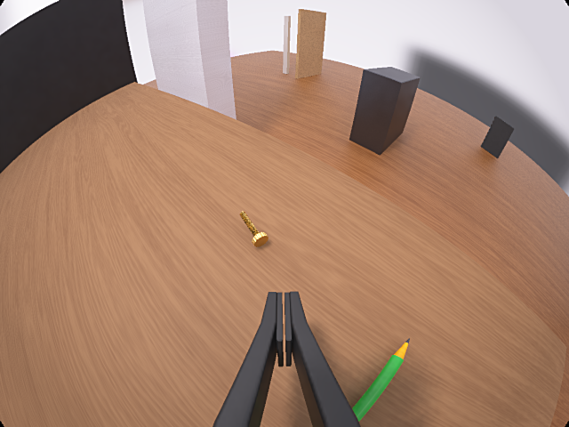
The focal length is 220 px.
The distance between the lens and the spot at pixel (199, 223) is 17.2cm.
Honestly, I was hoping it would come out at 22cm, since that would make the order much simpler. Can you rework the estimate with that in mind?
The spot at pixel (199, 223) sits 17.2cm from the camera.
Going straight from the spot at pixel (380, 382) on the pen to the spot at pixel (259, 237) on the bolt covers 12.3cm.
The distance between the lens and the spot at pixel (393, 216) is 18.2cm.
